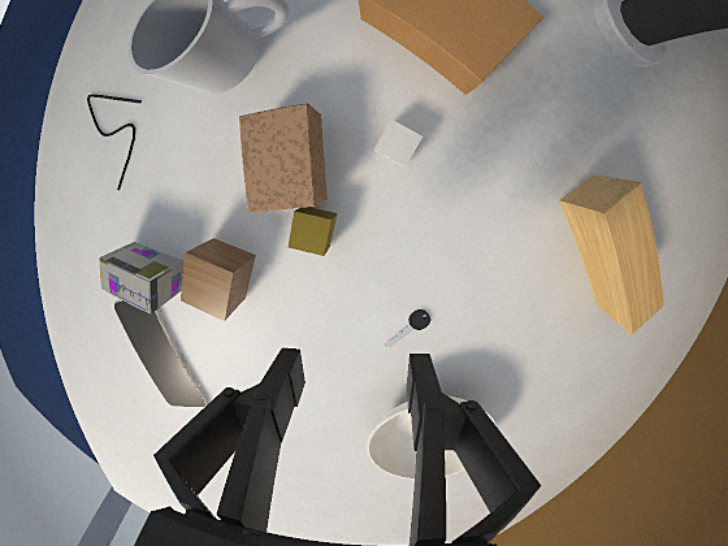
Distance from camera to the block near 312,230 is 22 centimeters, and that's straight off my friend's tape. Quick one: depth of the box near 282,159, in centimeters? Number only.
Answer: 18.6
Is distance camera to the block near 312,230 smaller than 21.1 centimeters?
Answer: no
